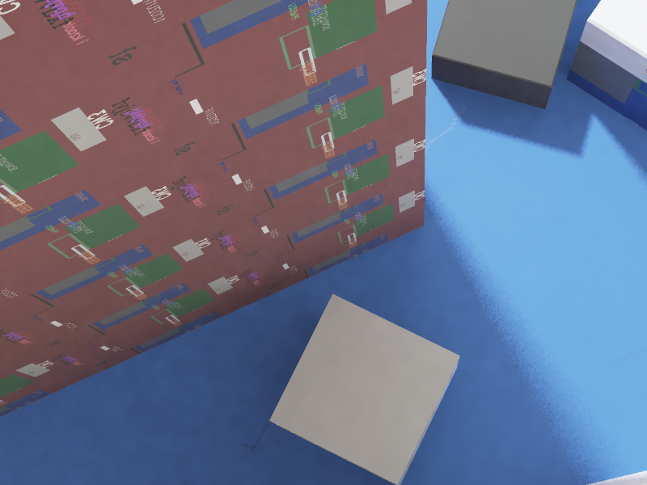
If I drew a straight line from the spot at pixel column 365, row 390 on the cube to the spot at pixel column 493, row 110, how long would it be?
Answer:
Approx. 9.9 cm.
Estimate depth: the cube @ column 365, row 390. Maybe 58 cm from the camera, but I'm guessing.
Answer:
Approx. 37.8 cm.
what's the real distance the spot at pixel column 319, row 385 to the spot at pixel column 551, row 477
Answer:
Approx. 7.6 cm.
